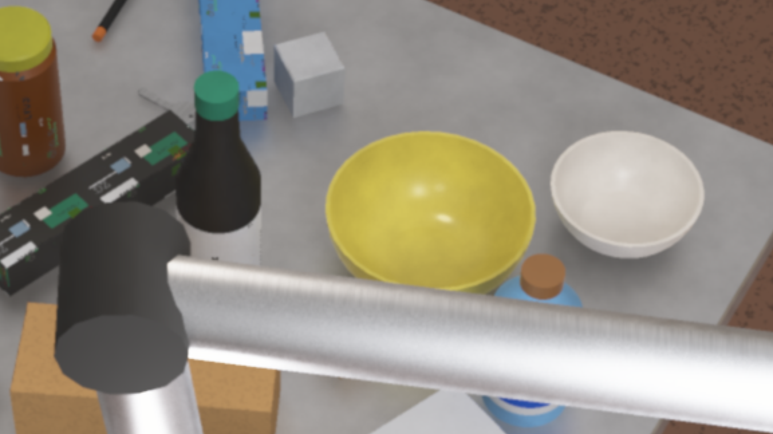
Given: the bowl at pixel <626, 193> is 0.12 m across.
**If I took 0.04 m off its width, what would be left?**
0.08 m

